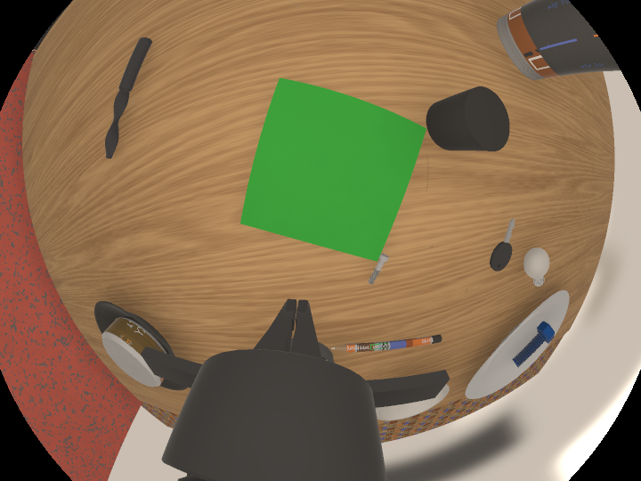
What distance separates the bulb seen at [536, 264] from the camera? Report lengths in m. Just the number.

0.12

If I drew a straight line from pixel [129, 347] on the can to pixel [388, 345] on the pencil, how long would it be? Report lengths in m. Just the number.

0.241

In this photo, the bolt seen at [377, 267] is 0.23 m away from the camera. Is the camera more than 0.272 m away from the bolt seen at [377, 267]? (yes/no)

no

